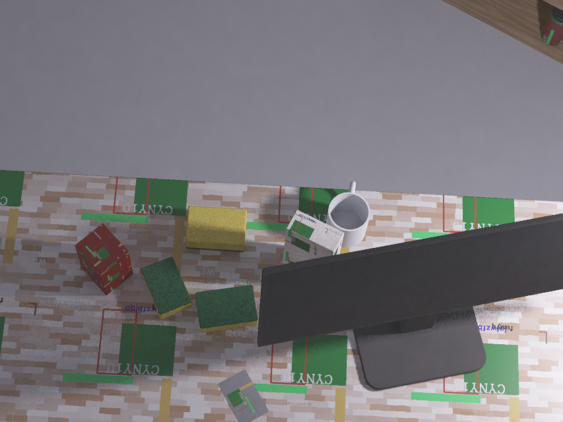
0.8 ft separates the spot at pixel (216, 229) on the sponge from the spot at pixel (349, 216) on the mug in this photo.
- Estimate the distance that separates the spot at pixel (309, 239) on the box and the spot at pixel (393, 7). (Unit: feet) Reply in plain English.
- 4.7 ft
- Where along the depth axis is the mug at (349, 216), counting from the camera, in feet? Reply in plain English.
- The camera is 7.7 ft from the mug at (349, 216).
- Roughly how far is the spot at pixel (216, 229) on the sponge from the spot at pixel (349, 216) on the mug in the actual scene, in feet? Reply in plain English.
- I'll go with the given 0.8 ft.
